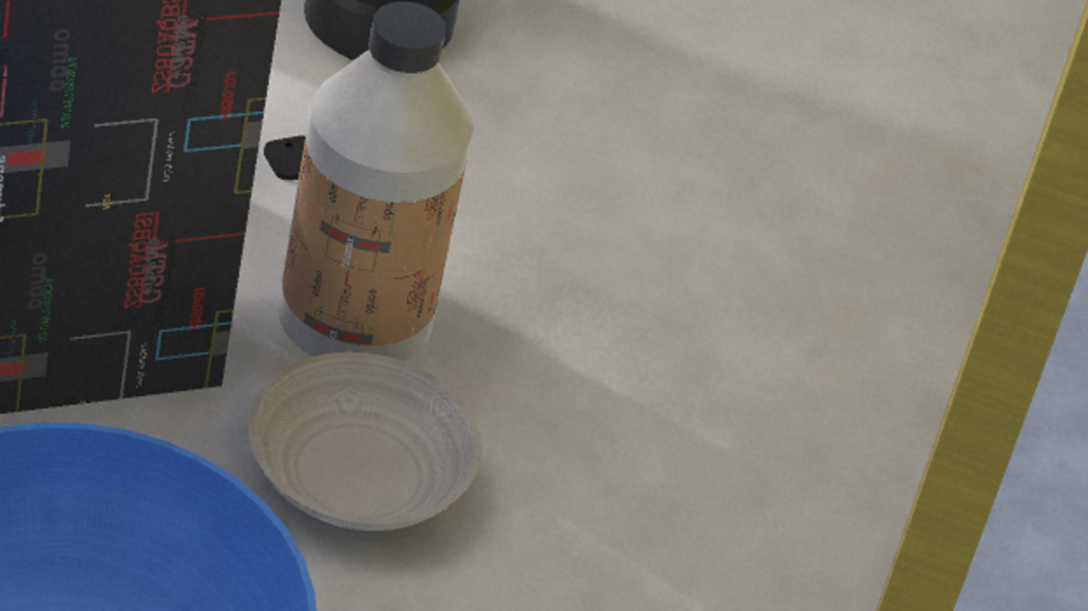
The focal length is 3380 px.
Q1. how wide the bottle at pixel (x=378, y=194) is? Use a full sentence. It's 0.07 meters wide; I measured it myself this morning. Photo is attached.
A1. Measured across, the bottle at pixel (x=378, y=194) comes to 0.07 meters.

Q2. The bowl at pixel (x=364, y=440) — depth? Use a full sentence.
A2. The range from the camera to the bowl at pixel (x=364, y=440) is 1.48 meters.

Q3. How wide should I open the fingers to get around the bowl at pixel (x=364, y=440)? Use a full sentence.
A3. The physical width of the bowl at pixel (x=364, y=440) comes out to 0.1 meters.

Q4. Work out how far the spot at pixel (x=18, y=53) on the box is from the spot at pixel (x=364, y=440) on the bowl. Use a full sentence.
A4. Taking depth into account, the spot at pixel (x=18, y=53) on the box and the spot at pixel (x=364, y=440) on the bowl are 0.26 meters apart.

